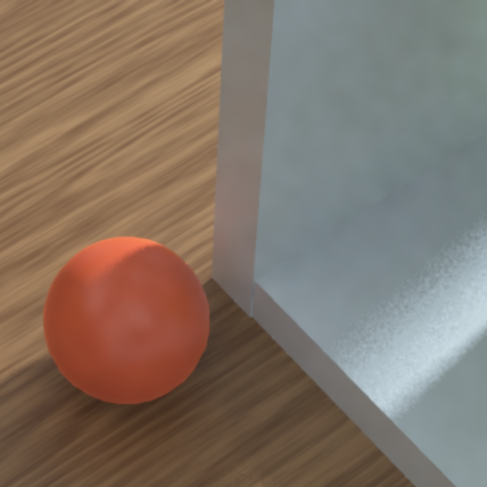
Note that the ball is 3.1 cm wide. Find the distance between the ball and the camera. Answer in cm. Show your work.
Actual span = 3.1 cm (from the question)
Endpoints: (43, 320), (208, 320)
Span in the image = 208 − 43 = 165 px
Focal length ≈ 1910 px
Distance from the camera = focal length × actual span ÷ span in the image = 1910 × 3.1 ÷ 165 = 35.9 cm
